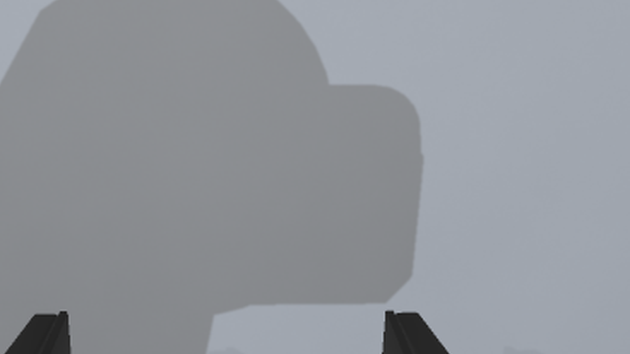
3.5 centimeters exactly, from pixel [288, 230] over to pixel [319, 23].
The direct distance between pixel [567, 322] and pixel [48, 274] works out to 9.2 centimeters.
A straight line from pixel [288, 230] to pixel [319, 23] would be 3.5 centimeters long.
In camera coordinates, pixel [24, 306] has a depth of 11.6 centimeters.
